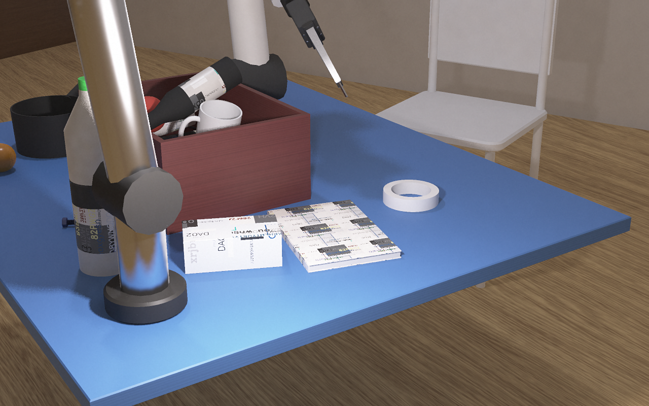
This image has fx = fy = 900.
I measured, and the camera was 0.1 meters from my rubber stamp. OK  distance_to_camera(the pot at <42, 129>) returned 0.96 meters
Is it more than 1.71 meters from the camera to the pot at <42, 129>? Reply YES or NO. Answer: NO.
